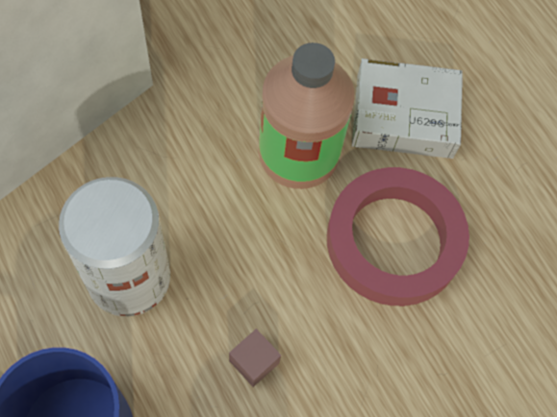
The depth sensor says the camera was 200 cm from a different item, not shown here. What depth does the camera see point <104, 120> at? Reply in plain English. Seen from the camera, point <104, 120> lies at a depth of 71.3 cm.
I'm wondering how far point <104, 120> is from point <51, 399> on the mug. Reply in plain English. The Euclidean distance from point <51, 399> on the mug to point <104, 120> measures 24 cm.
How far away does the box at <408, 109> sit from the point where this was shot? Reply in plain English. The box at <408, 109> has a depth from the camera of 70.3 cm.
